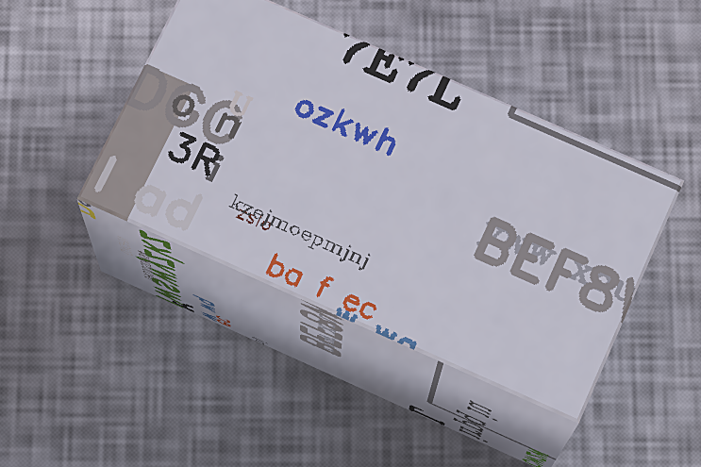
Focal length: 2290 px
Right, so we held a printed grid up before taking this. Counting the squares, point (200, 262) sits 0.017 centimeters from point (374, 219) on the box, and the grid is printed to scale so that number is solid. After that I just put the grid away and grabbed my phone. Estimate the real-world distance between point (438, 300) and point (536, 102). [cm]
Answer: 11.3 centimeters
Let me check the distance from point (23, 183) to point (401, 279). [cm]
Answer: 13.7 centimeters
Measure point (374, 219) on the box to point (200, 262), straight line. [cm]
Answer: It looks closer to 4.6 centimeters, so I'd double-check that 0.017 centimeters.
